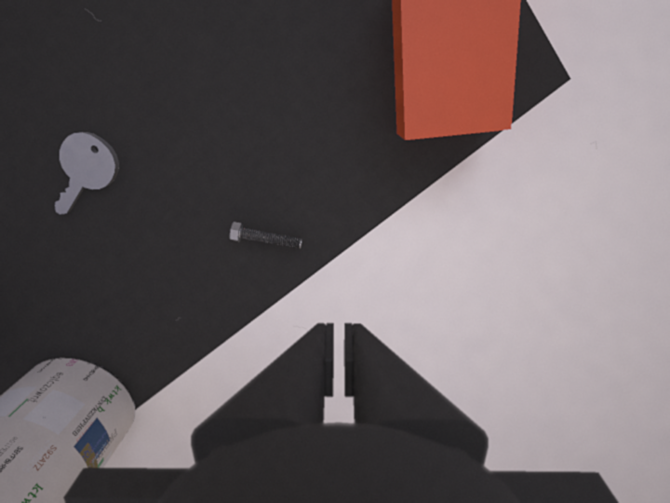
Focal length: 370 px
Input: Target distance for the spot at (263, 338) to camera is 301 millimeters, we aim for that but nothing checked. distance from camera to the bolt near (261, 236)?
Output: 200 millimeters
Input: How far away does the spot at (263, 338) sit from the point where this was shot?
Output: 233 millimeters
